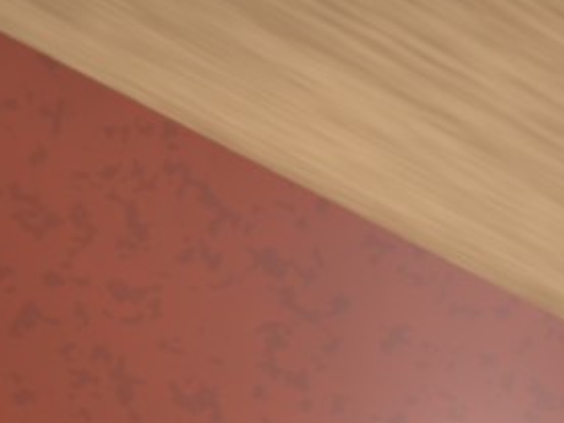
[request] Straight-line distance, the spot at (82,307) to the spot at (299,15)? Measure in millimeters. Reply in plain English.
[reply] About 91 mm, straight-line.
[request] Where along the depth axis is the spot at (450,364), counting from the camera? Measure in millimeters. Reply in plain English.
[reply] Close to 234 mm.
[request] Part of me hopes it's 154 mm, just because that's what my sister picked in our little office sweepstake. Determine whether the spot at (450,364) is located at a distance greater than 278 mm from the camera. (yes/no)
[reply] no
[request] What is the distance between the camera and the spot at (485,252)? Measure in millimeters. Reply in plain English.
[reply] Somewhere near 222 mm.
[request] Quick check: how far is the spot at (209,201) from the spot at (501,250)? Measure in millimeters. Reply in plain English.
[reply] Straight line: 72 mm.
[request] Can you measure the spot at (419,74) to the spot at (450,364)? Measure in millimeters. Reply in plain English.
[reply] Close to 76 mm.
